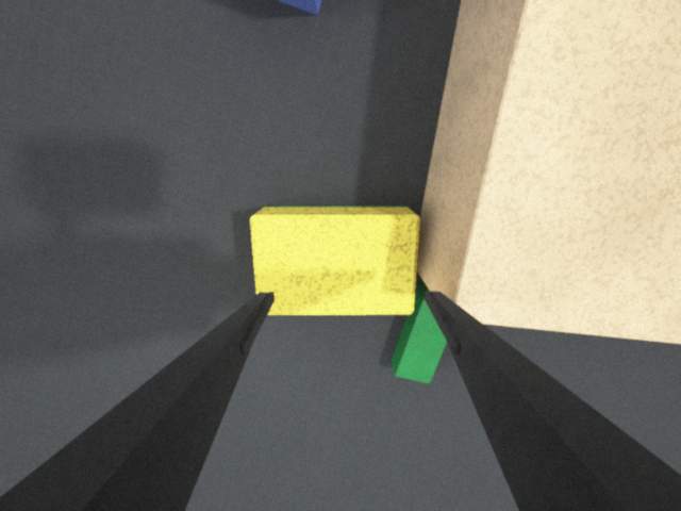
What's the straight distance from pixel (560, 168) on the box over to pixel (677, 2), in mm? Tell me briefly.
~60mm

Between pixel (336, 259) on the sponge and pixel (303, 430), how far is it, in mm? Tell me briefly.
Close to 160mm.

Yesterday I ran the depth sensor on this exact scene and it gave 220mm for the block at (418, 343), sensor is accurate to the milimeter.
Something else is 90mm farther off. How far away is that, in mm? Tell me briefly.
That would be 310mm.

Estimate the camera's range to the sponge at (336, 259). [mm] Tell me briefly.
184mm.

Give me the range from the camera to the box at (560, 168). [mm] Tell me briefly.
127mm from the camera.

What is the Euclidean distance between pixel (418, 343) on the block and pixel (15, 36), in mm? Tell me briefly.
I get 290mm.

